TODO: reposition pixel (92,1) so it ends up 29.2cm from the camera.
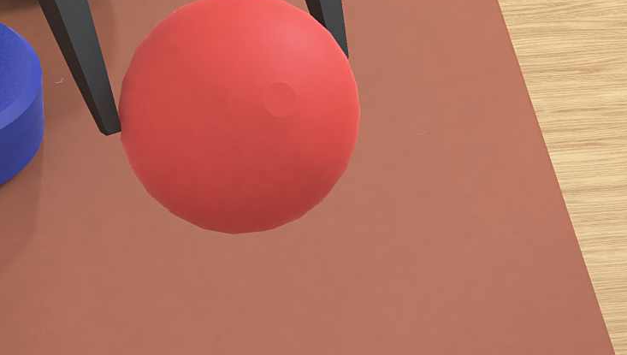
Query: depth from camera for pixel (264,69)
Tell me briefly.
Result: Around 77.7cm.
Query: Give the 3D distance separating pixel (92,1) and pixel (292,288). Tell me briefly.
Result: Roughly 20.8cm in a straight line.
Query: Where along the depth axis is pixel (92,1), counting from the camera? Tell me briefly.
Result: Somewhere near 122.1cm.
